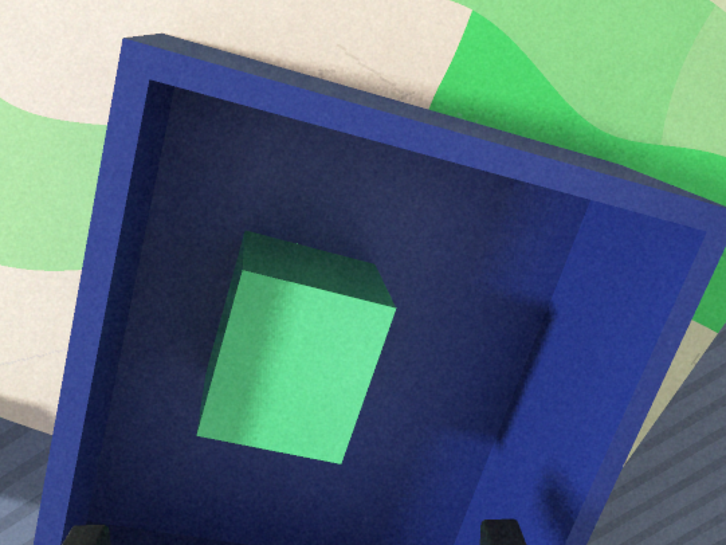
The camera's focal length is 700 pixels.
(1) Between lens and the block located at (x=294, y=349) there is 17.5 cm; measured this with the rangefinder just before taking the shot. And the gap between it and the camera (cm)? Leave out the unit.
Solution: 17.5
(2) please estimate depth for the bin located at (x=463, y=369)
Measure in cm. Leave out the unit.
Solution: 22.3
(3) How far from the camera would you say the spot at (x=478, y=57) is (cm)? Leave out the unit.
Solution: 19.4
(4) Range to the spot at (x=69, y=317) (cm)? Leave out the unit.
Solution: 20.2
